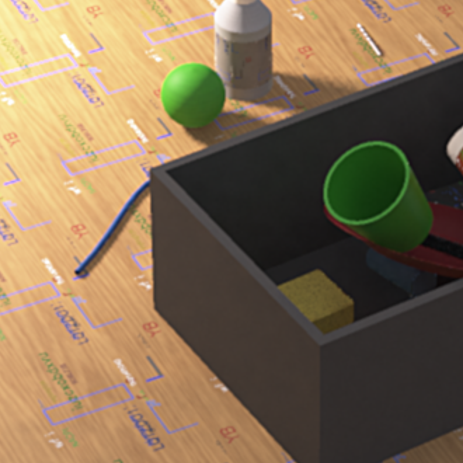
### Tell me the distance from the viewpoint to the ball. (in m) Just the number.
3.62

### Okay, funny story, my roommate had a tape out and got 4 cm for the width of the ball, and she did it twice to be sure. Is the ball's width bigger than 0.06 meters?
No

